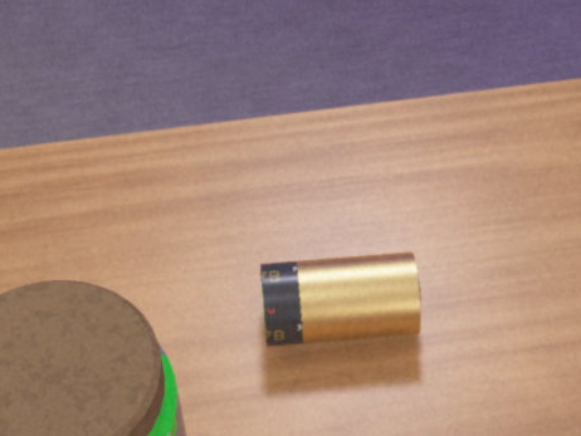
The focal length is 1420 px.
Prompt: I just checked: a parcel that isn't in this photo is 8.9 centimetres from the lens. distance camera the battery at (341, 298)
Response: 54.6 centimetres.

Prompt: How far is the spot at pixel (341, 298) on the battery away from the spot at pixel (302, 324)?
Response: 1.8 centimetres.

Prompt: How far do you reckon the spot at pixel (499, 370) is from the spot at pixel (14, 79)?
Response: 143.9 centimetres.

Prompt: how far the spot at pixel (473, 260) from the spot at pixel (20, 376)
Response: 23.5 centimetres.

